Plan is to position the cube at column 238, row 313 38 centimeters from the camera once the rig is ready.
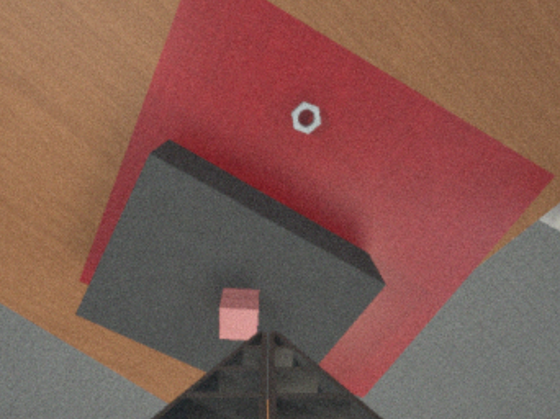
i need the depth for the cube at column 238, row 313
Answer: Approx. 33.2 centimeters
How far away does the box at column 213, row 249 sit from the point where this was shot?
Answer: Approx. 34.9 centimeters
